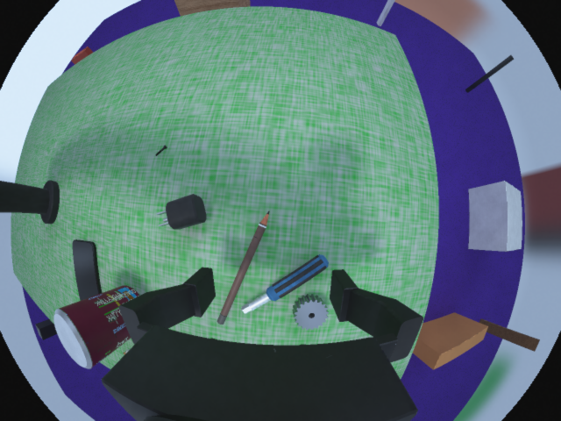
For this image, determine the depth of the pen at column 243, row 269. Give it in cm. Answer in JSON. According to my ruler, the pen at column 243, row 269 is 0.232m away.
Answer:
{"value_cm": 23.2}
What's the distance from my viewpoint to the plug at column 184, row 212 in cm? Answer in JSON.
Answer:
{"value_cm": 20.6}
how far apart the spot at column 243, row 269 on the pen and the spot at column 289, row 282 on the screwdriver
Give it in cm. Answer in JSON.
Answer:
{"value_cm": 6.1}
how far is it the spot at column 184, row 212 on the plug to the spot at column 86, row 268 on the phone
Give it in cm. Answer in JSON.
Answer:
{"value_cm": 28.4}
